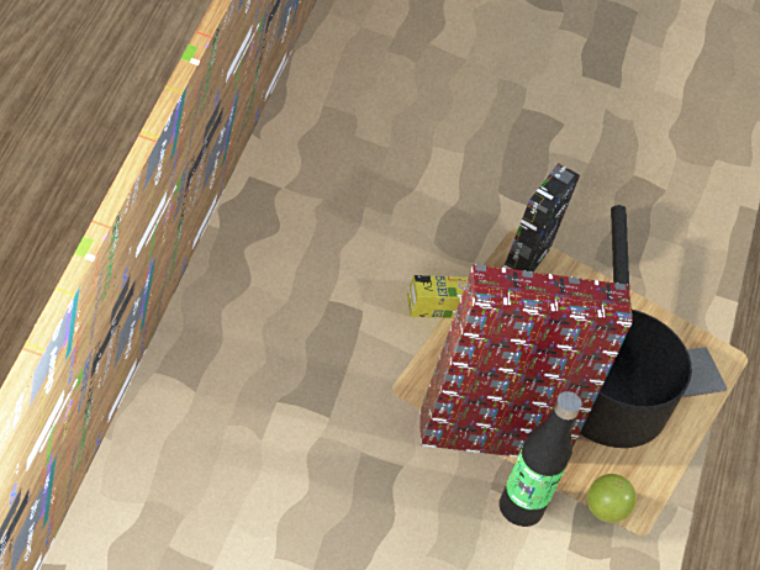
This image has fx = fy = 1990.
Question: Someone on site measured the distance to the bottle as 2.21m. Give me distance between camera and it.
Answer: 2.21m.

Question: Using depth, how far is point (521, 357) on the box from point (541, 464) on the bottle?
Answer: 0.12m.

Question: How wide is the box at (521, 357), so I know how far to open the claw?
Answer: 0.19m.

